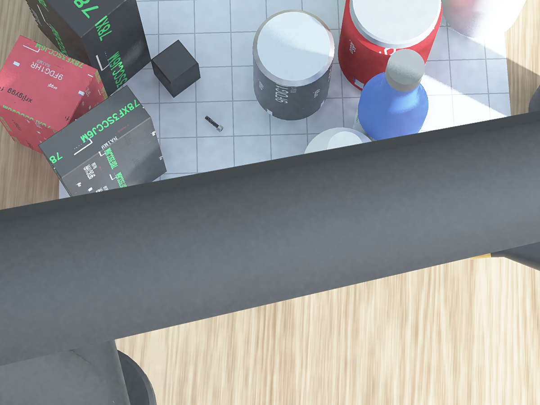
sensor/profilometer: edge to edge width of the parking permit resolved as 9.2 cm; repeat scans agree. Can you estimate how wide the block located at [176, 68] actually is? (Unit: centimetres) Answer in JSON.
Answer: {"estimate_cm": 4.1}
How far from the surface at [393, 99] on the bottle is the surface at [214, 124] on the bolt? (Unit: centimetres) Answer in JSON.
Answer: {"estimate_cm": 24.6}
